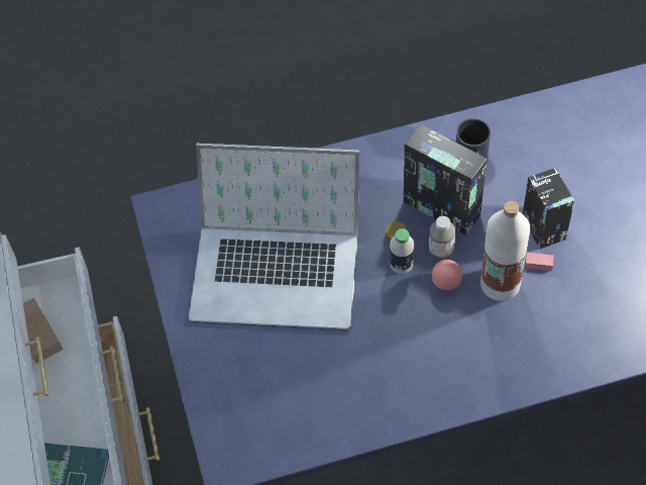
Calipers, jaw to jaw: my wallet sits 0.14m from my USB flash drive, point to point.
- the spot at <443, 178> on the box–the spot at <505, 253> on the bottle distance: 0.24m.
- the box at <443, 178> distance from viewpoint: 2.96m.
